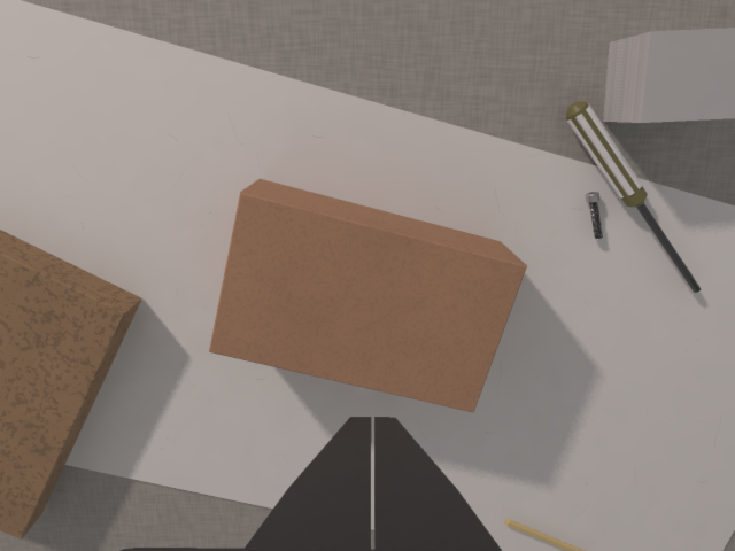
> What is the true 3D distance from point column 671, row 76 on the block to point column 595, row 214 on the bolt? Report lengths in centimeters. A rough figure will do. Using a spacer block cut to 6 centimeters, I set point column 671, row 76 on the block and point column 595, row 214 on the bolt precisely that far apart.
6 centimeters.
